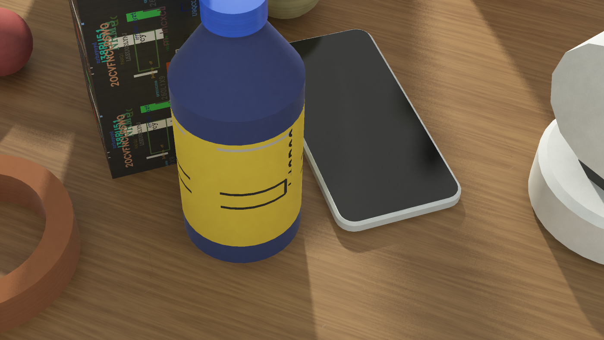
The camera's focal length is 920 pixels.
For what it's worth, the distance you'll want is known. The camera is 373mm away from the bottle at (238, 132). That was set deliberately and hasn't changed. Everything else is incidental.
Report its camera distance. 373mm
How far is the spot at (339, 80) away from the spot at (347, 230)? ~102mm
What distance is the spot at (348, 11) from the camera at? ~568mm
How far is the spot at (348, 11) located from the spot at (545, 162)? ~177mm
